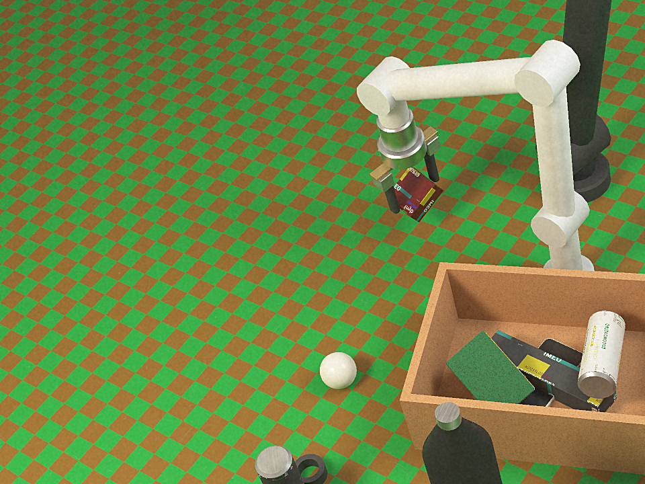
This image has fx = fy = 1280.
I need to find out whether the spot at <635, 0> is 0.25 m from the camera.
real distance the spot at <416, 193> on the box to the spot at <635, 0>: 0.69 m
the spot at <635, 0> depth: 2.47 m
